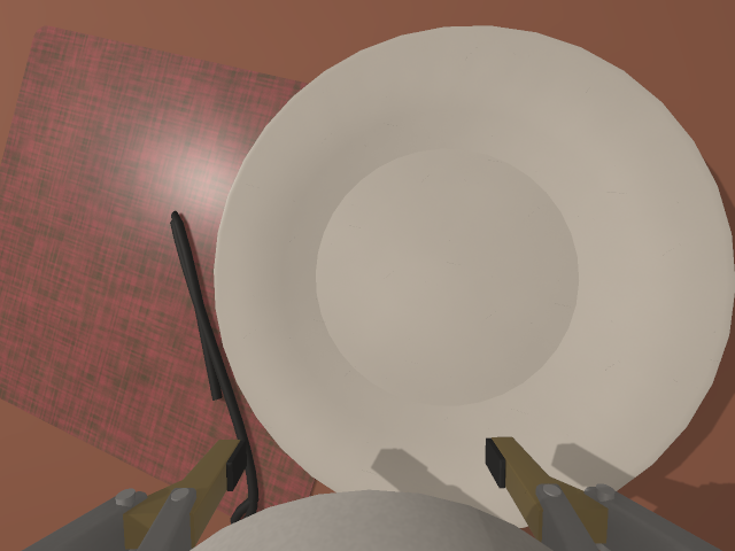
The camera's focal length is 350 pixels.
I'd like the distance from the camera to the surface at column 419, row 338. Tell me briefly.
Roughly 0.188 m.
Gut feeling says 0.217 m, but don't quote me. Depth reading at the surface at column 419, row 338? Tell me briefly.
Its depth is about 0.188 m.
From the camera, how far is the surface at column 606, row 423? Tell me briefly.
Close to 0.158 m.
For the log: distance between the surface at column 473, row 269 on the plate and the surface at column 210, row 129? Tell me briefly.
0.179 m
